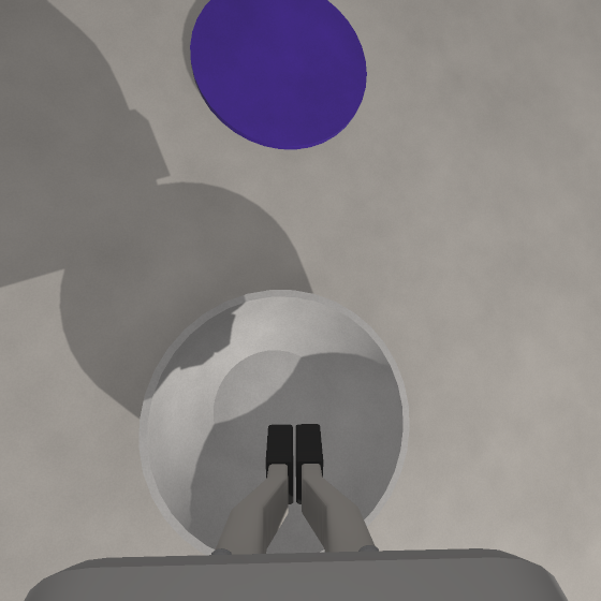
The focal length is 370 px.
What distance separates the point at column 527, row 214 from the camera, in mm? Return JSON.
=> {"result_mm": 228}
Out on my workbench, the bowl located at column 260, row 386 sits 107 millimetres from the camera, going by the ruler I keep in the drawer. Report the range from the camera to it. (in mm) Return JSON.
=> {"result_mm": 107}
